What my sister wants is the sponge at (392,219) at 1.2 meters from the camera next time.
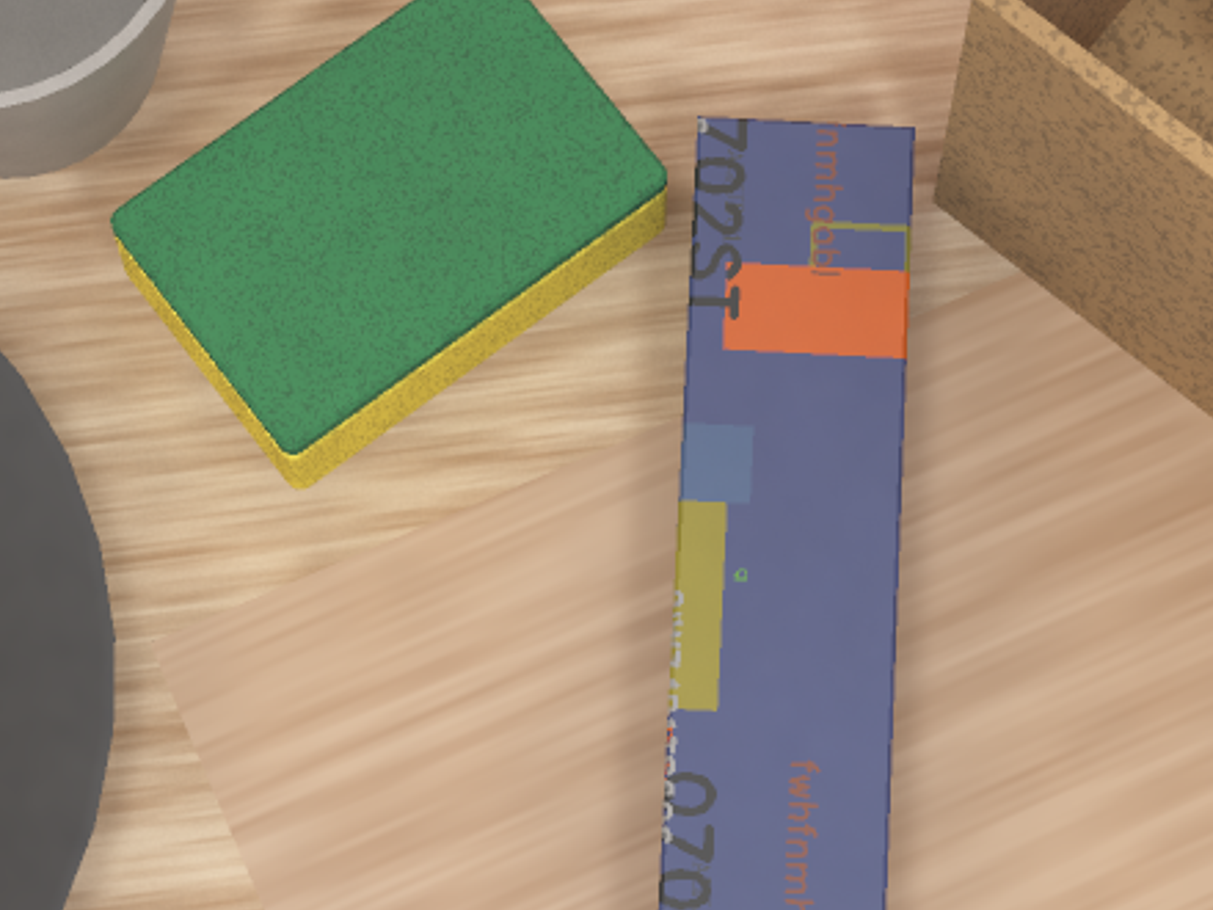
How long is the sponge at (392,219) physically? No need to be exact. 0.1 meters.
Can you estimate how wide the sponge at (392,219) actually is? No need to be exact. 0.07 meters.
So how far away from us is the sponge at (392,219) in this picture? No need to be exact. 1.01 meters.
